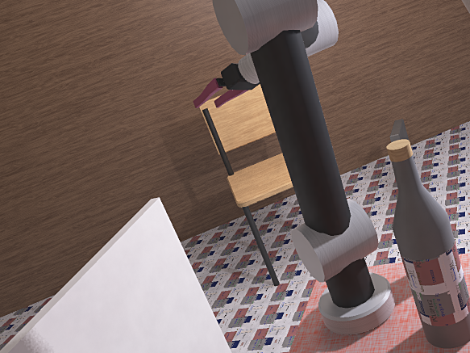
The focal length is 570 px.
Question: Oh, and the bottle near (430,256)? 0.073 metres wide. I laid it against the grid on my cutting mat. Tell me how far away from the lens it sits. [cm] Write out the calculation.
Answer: Real size ≈ 7.3 cm, as given
Edges: (400, 251), (453, 235)
Apparent size = √((453 − 400)² + (251 − 235)²) = 55 px
Distance from the camera = focal length × real size / apparent size = 570 × 7.3 / 55 = 75.7 cm
